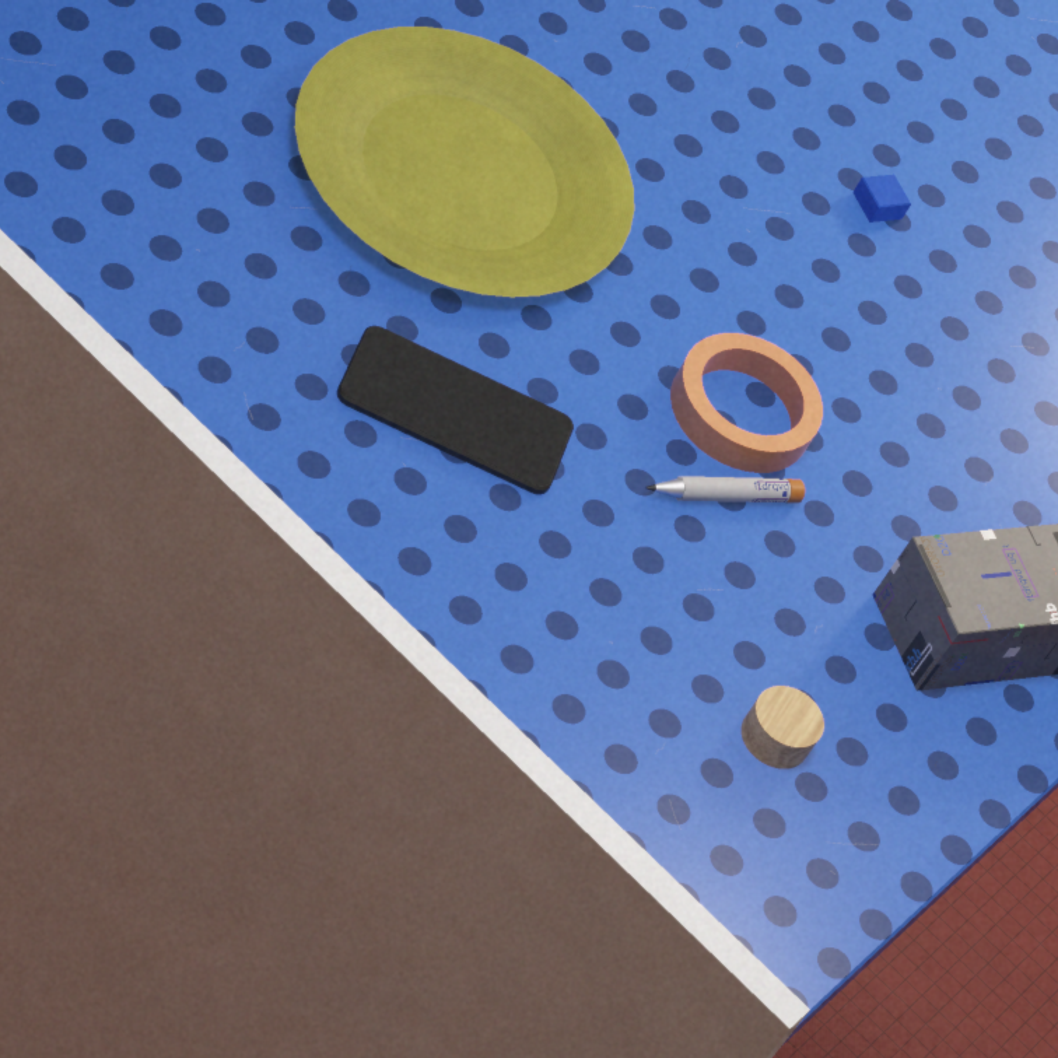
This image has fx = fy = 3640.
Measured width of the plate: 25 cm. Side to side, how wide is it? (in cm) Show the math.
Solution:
Physical span ≈ 25.0 cm (as stated)
There's nothing to calculate: the width is 25.0 cm.
